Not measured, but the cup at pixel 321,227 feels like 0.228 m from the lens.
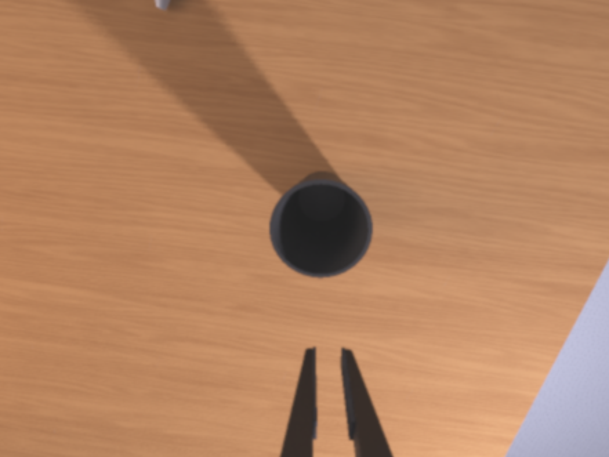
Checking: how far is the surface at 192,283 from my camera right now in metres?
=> The surface at 192,283 sits about 0.37 m away.
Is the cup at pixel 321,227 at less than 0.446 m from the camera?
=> yes
